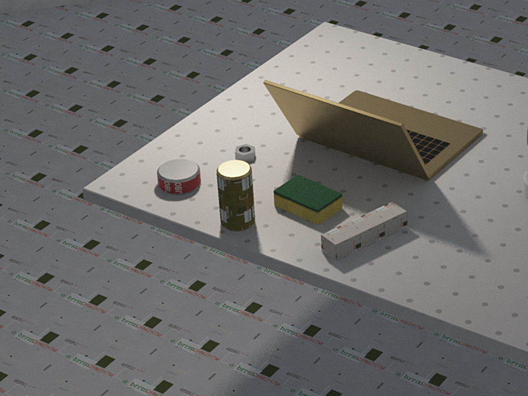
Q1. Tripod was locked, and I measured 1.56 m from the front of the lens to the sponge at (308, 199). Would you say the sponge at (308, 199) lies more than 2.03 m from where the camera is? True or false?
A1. false

